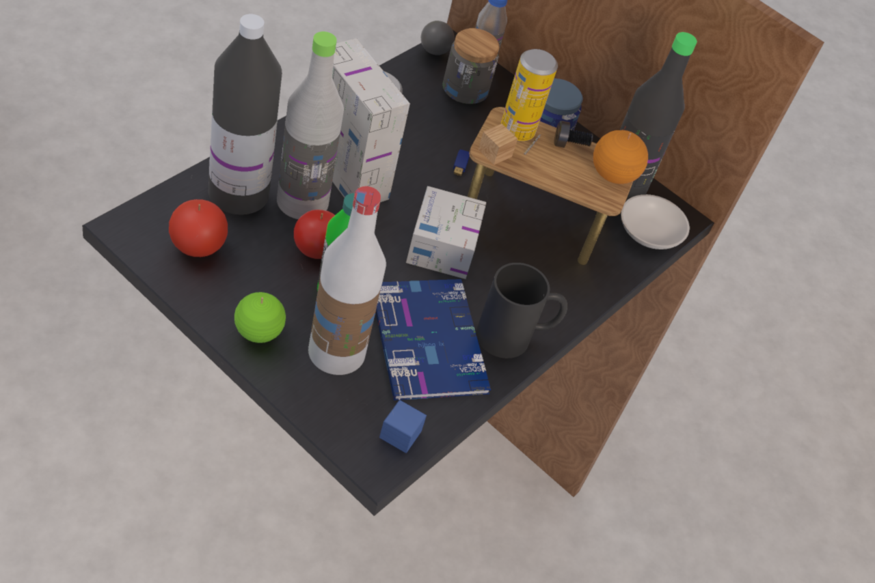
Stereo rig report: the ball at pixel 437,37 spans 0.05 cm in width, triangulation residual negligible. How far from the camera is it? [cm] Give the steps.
0.05 cm can't be right, so I'll go by the picture.
Real size ≈ 5.4 cm
Endpoints: (425, 26), (449, 49)
Apparent size = √((449 − 425)² + (49 − 26)²) = 33 px
Focal length ≈ 1180 px
Depth = focal length × real size / apparent size = 1180 × 5.4 / 33 = 193.1 cm
